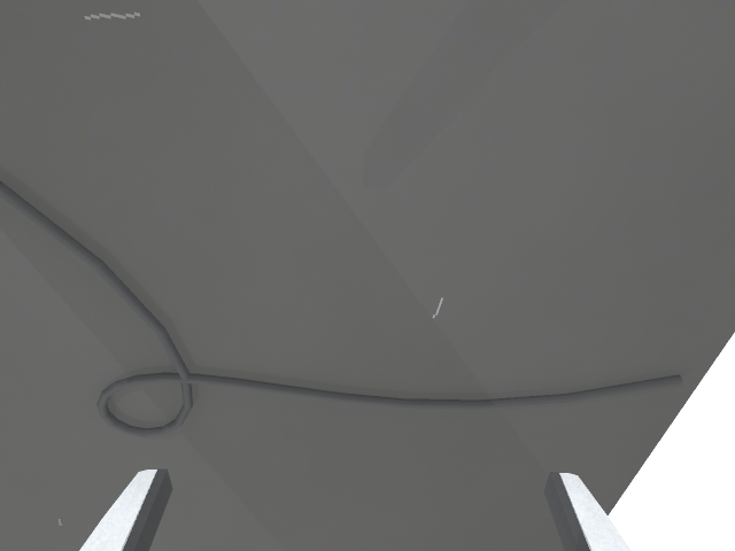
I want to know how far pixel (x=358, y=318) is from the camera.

Pixel (x=358, y=318) sits about 162 millimetres away.

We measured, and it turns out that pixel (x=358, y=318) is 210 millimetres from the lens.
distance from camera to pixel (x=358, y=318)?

210 millimetres.

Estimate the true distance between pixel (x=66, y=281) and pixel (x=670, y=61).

I get 236 millimetres.

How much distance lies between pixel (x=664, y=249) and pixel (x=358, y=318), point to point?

Straight line: 127 millimetres.

